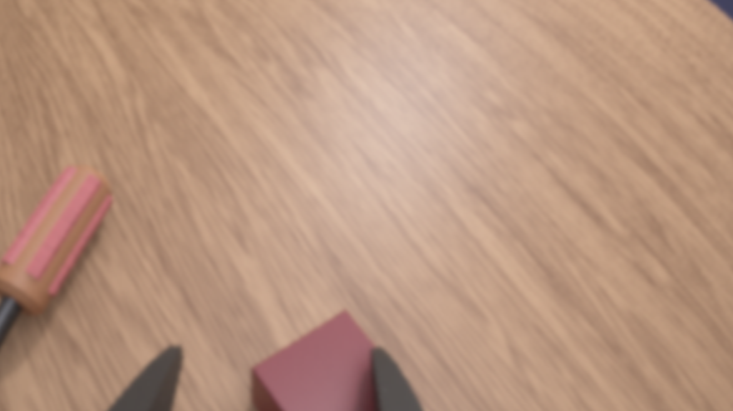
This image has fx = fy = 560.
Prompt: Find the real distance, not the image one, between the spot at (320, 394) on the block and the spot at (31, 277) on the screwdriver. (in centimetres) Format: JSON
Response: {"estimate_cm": 11.7}

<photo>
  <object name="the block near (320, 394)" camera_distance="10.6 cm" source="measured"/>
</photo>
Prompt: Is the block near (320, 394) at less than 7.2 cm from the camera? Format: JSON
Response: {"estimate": false}

